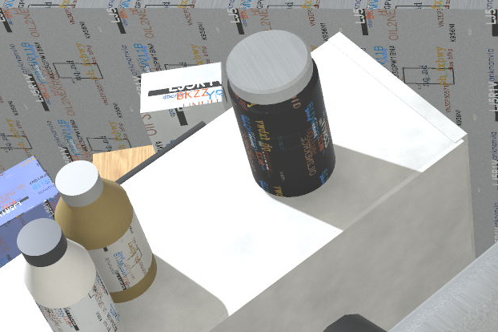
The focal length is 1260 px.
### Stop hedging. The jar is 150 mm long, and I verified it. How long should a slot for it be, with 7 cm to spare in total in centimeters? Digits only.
22

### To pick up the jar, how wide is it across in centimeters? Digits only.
7.3

